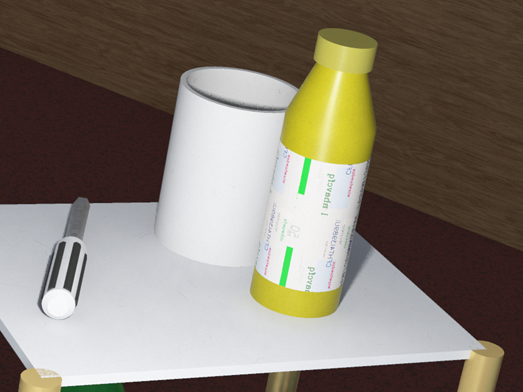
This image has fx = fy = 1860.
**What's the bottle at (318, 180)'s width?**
1.8 inches

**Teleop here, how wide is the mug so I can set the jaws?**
2.3 inches

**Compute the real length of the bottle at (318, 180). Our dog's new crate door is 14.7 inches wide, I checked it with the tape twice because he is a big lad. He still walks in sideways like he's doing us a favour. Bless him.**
5.9 inches

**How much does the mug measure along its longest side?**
4.3 inches

